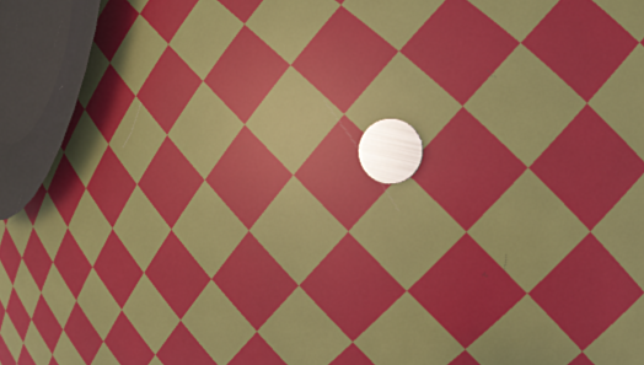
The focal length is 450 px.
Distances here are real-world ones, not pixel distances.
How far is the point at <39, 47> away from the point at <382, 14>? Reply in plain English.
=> Going straight from the point at <39, 47> to the point at <382, 14> covers 8.6 inches.
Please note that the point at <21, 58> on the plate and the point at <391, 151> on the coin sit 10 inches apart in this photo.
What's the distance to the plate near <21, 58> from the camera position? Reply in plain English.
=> The camera depth at the plate near <21, 58> is 9.7 inches.
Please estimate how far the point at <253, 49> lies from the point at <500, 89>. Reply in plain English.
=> The Euclidean distance from the point at <253, 49> to the point at <500, 89> measures 3.8 inches.
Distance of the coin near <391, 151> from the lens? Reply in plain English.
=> The camera is separated from the coin near <391, 151> by 6 inches.
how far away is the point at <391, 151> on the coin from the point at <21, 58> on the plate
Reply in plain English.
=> The straight-line distance between the point at <21, 58> on the plate and the point at <391, 151> on the coin is 10 inches.
